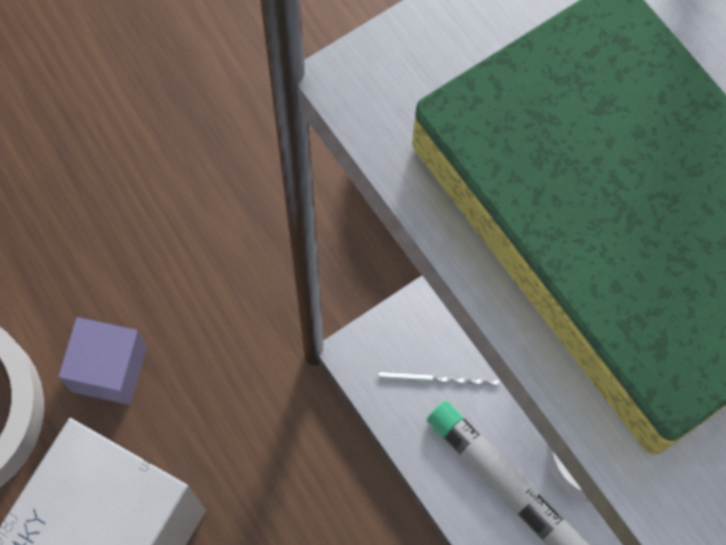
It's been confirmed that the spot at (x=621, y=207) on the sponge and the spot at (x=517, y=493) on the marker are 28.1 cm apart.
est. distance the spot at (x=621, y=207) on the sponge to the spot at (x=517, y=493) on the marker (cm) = 28.1
